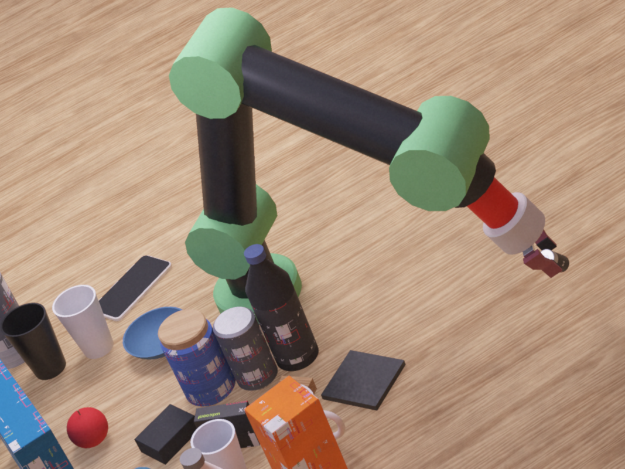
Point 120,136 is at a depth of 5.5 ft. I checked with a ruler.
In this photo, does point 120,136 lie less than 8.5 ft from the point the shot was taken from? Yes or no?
yes
